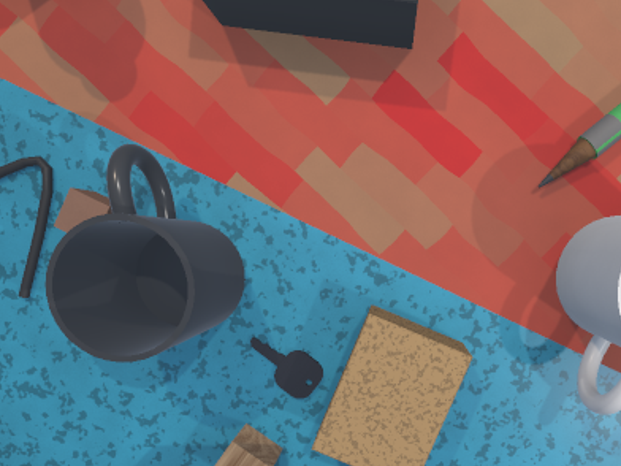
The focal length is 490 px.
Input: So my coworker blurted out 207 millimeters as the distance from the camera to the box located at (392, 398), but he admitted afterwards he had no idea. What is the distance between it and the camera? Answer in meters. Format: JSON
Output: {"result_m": 0.25}
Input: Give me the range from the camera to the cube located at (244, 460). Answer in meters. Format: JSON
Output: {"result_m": 0.274}
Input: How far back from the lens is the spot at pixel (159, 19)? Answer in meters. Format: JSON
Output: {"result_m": 0.316}
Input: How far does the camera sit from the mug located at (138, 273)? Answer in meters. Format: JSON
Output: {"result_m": 0.311}
